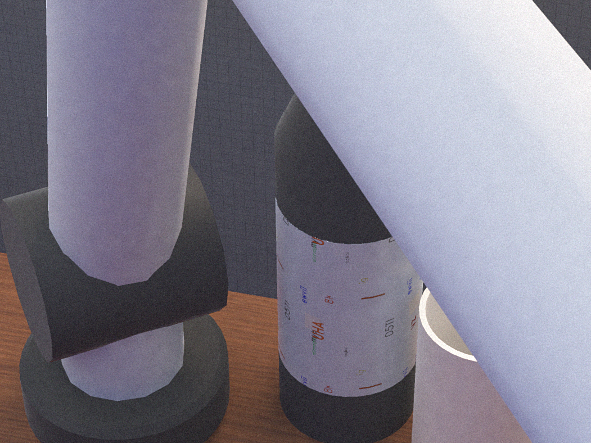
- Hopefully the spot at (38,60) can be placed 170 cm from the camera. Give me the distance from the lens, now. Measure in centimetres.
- 126 cm
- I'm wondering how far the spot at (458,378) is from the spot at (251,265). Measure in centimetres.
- 49.3 cm
